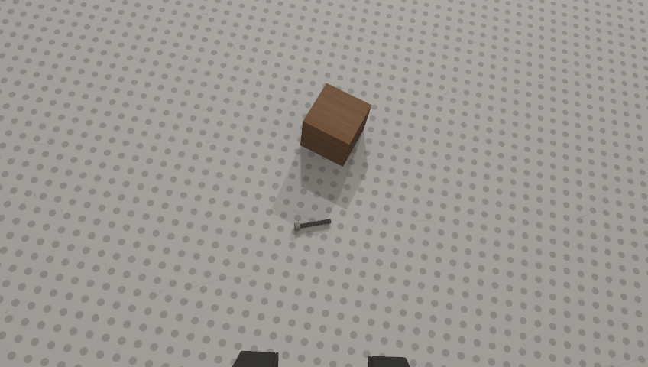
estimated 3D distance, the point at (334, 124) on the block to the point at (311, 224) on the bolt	6 centimetres
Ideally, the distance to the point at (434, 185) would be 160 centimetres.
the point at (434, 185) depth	33 centimetres
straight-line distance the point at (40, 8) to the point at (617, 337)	41 centimetres
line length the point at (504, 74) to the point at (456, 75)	3 centimetres
